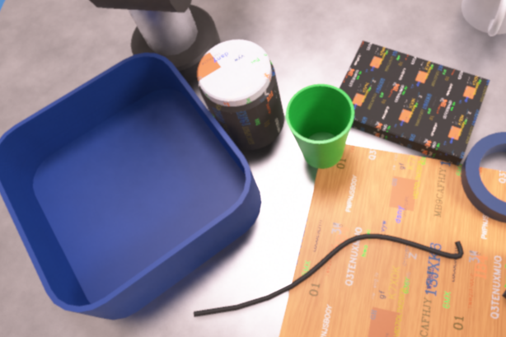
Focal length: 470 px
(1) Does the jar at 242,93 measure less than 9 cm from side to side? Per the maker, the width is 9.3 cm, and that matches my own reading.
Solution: Nope.
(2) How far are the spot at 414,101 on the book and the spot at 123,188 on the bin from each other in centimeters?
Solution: About 42.6 cm.
